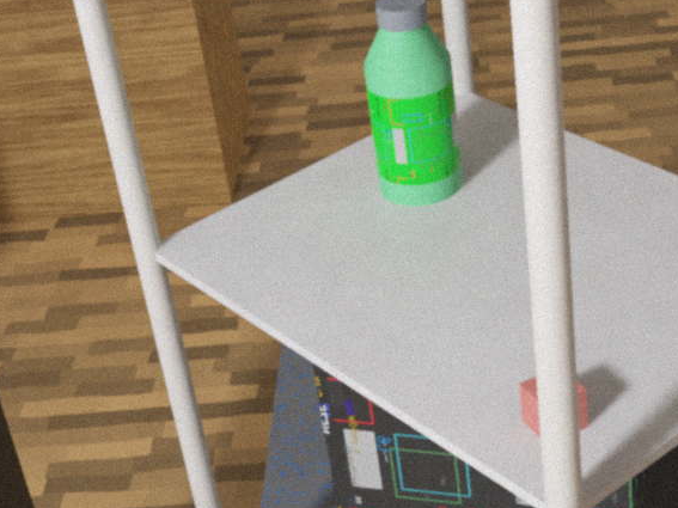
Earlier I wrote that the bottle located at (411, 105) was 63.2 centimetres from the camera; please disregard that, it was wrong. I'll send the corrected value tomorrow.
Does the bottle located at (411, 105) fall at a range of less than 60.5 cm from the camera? no
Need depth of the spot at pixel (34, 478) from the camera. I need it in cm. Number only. 229.3
